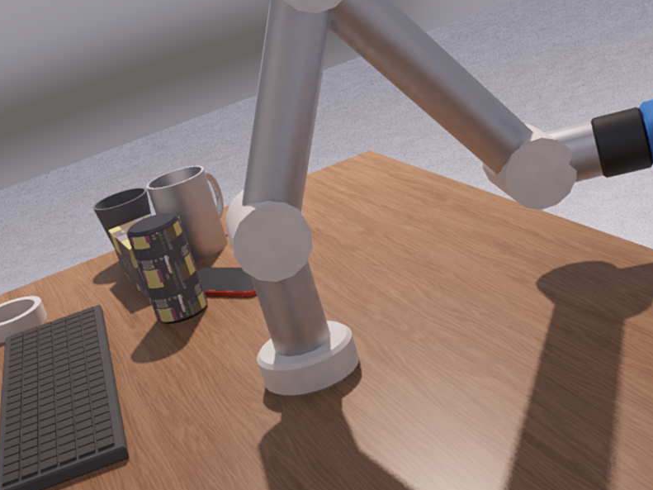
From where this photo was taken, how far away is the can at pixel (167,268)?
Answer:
approx. 1.339 m
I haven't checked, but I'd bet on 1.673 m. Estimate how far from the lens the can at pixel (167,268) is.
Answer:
approx. 1.339 m
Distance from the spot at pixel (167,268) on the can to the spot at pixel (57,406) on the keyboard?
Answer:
approx. 0.229 m
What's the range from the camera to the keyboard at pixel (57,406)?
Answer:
approx. 1.188 m
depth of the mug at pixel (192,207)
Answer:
approx. 1.547 m
